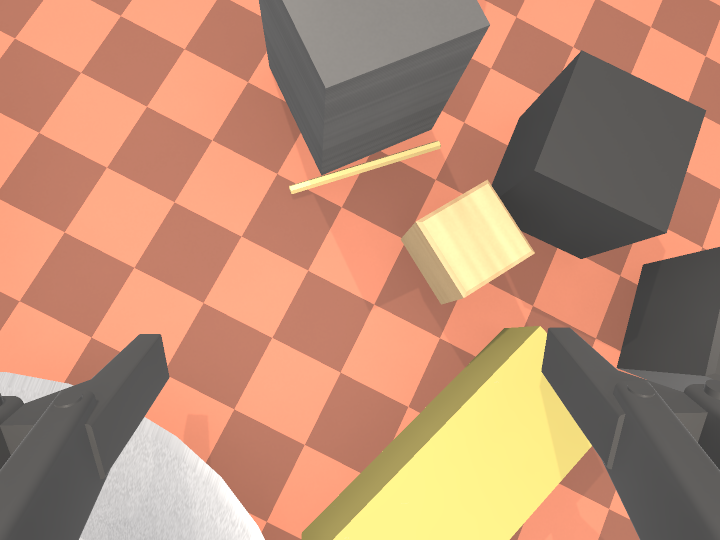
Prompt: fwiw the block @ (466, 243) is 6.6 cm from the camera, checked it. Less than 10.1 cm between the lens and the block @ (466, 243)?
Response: yes

